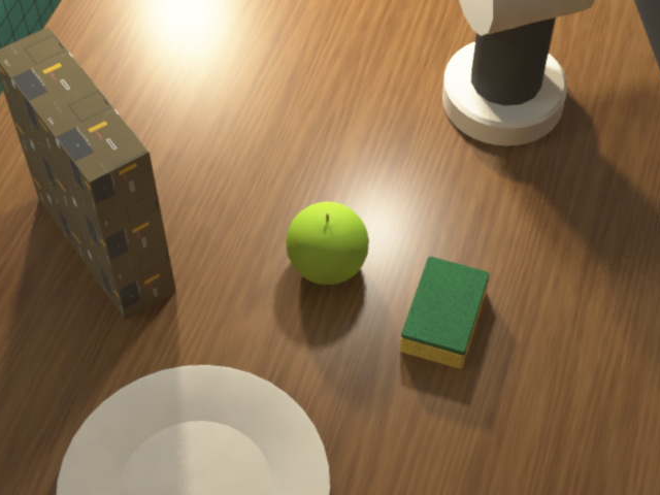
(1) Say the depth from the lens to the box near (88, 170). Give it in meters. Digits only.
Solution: 0.957
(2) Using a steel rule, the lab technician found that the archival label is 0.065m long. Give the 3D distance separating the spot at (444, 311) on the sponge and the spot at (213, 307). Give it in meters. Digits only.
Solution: 0.215
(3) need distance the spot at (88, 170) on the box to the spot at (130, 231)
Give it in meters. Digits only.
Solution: 0.086
